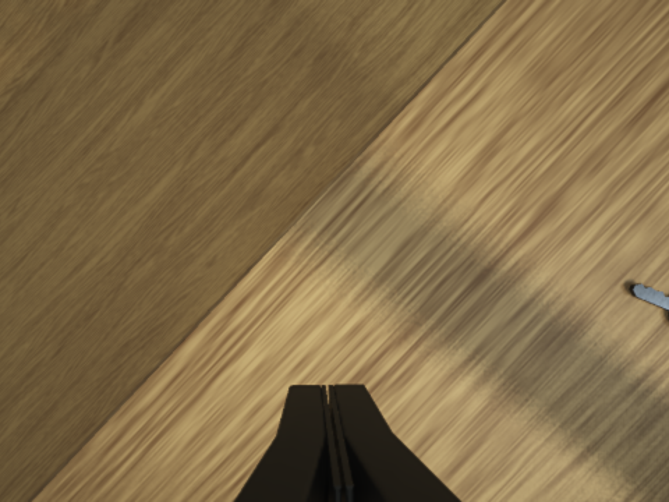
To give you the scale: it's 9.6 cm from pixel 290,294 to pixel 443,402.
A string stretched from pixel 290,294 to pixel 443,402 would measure 9.6 cm.
